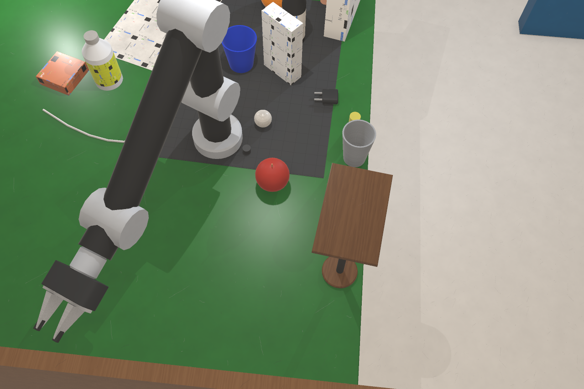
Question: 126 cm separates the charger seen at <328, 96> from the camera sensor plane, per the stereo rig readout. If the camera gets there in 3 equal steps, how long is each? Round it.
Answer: 42 cm

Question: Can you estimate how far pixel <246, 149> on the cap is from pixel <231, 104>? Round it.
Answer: 13 cm

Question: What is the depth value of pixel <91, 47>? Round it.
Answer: 118 cm

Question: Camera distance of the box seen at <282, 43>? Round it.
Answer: 120 cm

